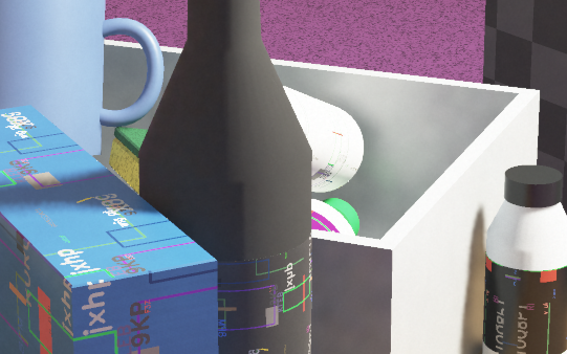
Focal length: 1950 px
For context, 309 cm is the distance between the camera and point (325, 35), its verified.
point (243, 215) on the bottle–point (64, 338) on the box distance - 8 cm
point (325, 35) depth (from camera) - 309 cm
